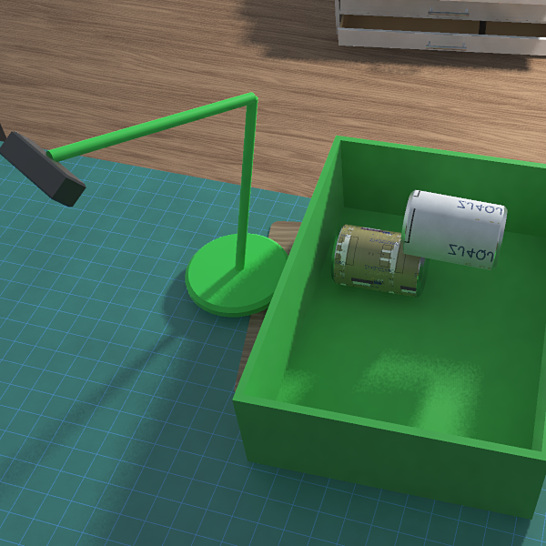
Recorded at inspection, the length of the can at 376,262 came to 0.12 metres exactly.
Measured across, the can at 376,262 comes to 0.075 metres.
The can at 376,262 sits 1.022 metres from the camera.
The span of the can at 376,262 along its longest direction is 0.12 metres.
